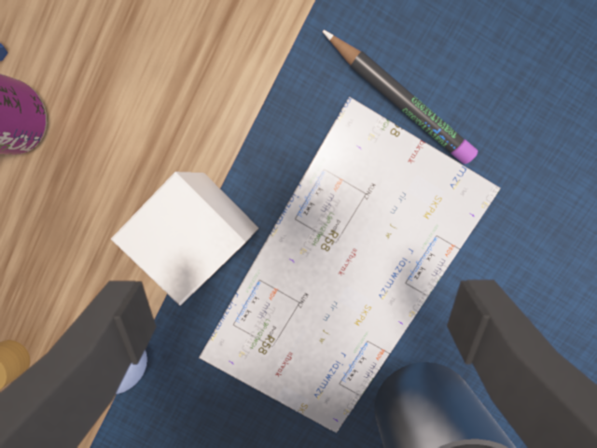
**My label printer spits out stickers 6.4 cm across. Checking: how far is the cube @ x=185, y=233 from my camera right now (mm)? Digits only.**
191

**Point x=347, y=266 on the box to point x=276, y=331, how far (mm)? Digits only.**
65

